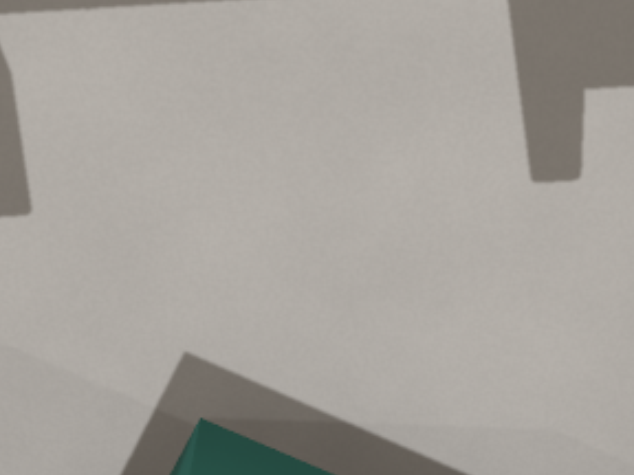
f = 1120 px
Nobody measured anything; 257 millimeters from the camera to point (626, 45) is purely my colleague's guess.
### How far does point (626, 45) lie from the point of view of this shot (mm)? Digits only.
166

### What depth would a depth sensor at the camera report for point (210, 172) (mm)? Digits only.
173

